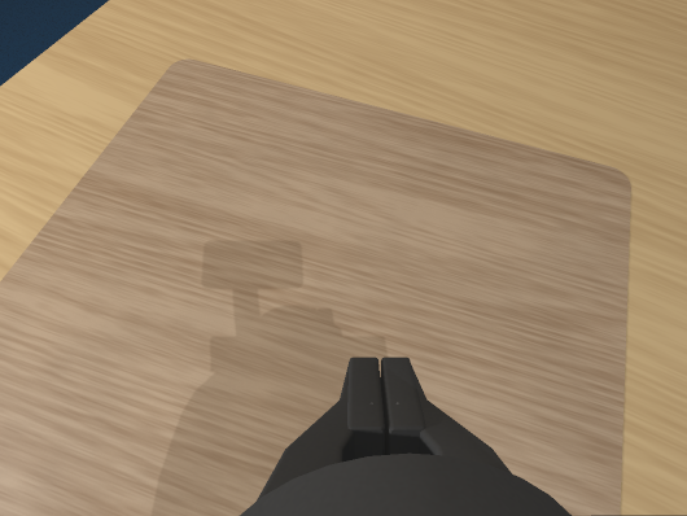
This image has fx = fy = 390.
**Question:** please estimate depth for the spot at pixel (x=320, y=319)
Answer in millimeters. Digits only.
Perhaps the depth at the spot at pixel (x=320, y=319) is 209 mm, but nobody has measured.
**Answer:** 250

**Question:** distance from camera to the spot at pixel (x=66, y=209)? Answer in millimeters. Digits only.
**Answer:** 292

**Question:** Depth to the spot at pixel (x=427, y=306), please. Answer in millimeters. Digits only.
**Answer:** 252

